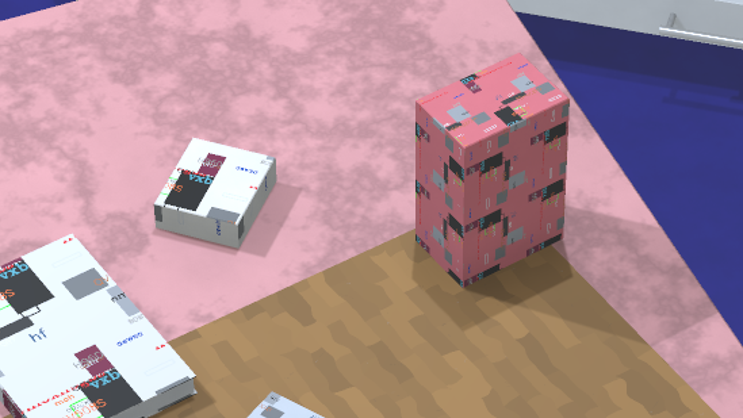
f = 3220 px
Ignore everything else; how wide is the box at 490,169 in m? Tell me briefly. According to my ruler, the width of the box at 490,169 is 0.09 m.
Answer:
0.09 m
